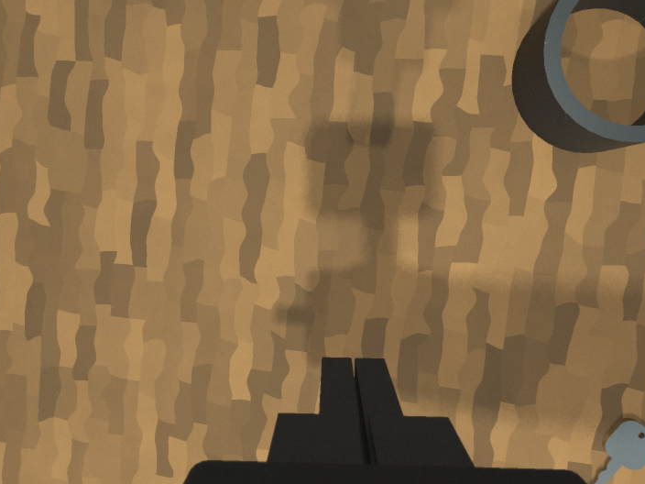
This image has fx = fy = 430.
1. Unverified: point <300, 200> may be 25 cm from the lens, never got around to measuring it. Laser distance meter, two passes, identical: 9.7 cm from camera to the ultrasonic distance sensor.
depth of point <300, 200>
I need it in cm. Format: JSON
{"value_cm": 28}
